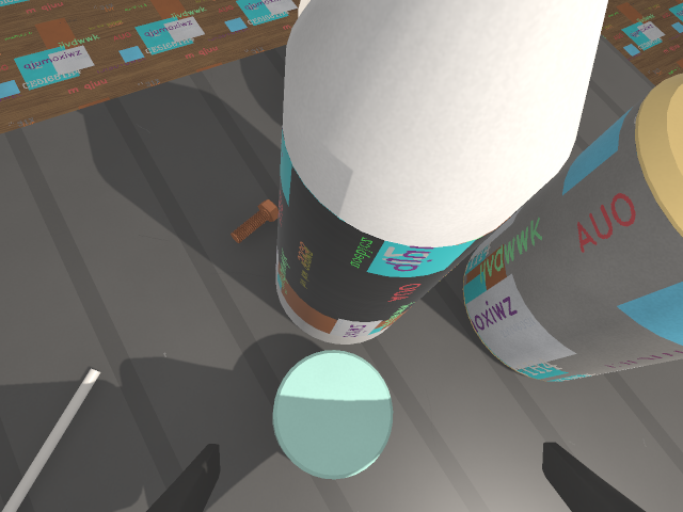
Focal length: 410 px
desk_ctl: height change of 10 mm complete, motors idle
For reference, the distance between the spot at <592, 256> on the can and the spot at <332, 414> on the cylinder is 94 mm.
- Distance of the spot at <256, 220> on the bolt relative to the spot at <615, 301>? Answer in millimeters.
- From the spot at <256, 220> on the bolt to the spot at <615, 301> it is 138 mm.
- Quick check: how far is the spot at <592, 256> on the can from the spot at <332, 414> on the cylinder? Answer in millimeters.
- The distance from the spot at <592, 256> on the can to the spot at <332, 414> on the cylinder is 94 mm.
